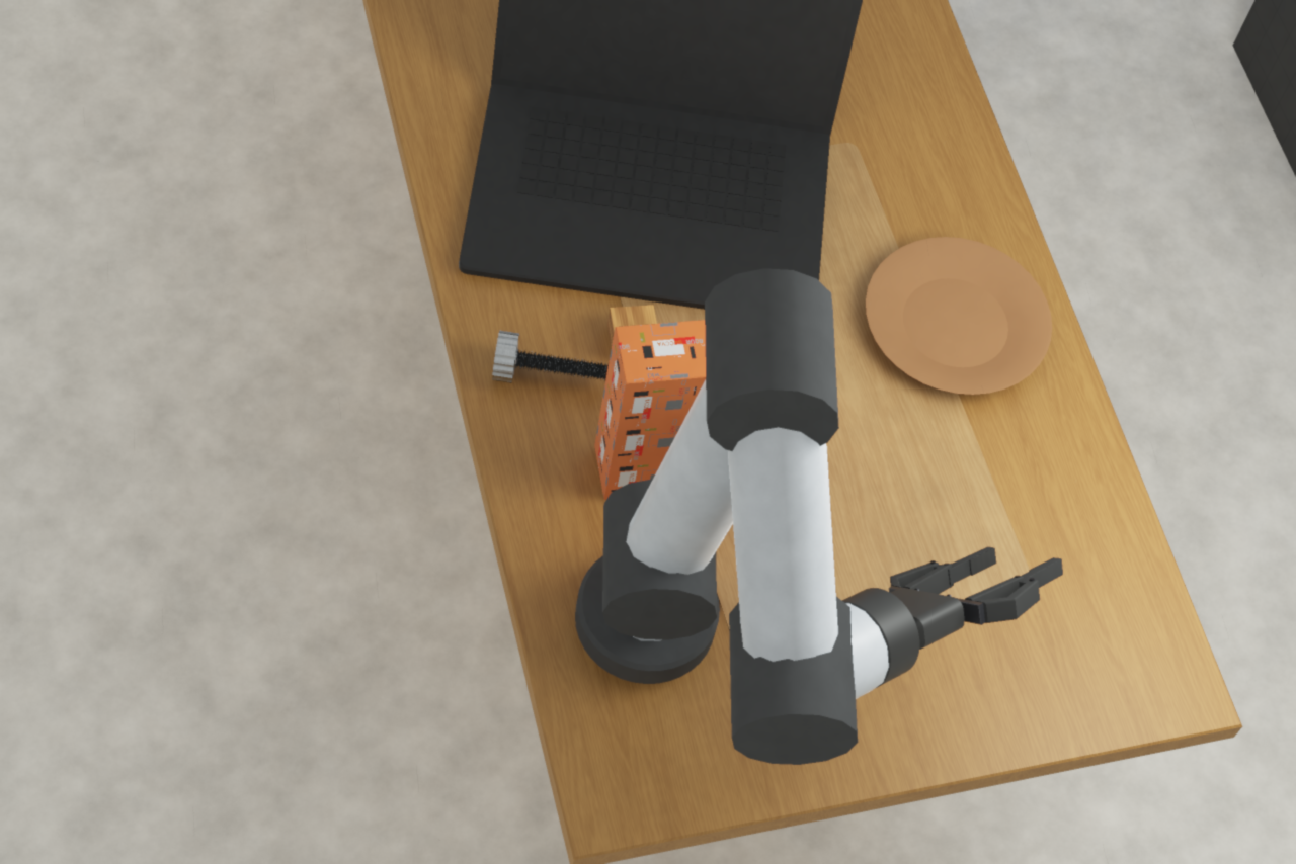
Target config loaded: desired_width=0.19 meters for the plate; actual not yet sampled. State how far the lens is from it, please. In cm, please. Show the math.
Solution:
True size ≈ 18.4 cm
Edge pixels: (870, 283), (1047, 347)
Size in pixels = √((1047 − 870)² + (347 − 283)²) = 188 px
Focal length ≈ 2260 px
Distance = focal length × true size / size in pixels = 2260 × 18.4 / 188 = 221.2 cm
